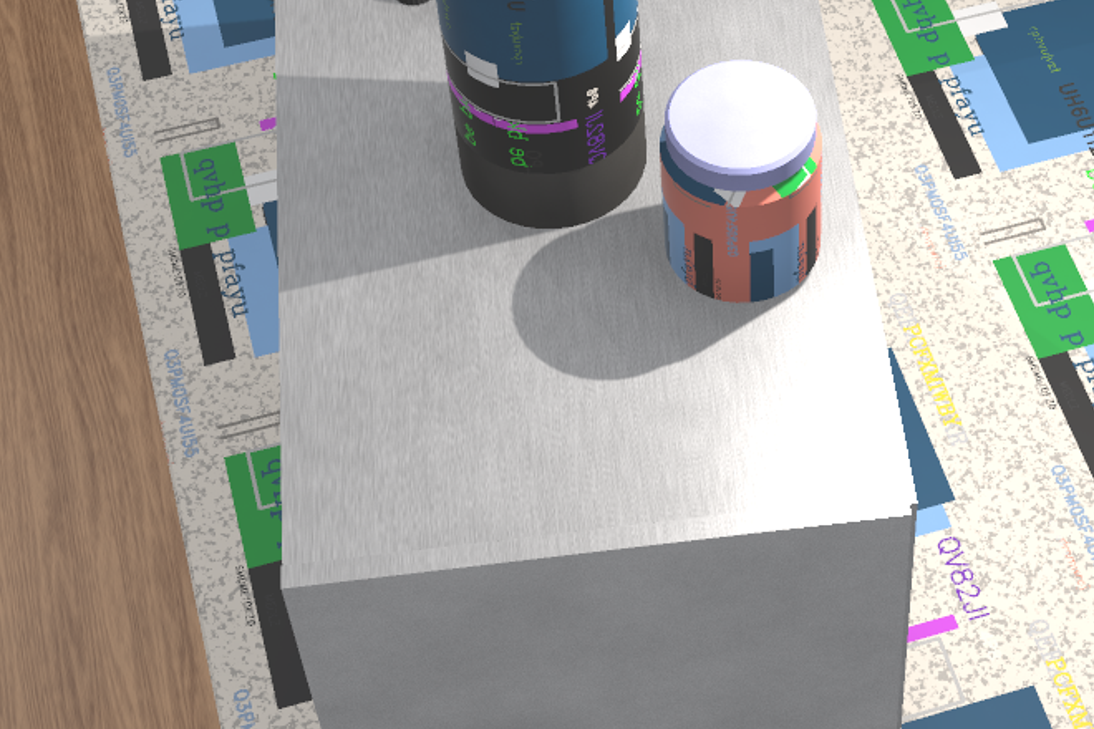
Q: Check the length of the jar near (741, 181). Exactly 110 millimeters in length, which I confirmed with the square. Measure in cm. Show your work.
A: True size = 11.0 cm (from the question)
There's nothing to calculate: the length is 11.0 cm.
